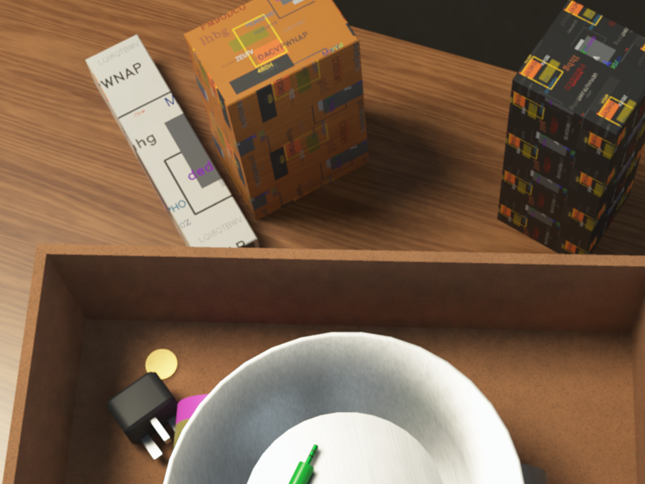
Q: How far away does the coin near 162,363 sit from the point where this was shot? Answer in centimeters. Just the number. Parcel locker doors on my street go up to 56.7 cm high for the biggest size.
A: 99.8
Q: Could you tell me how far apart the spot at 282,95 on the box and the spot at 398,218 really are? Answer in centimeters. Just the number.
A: 16.8
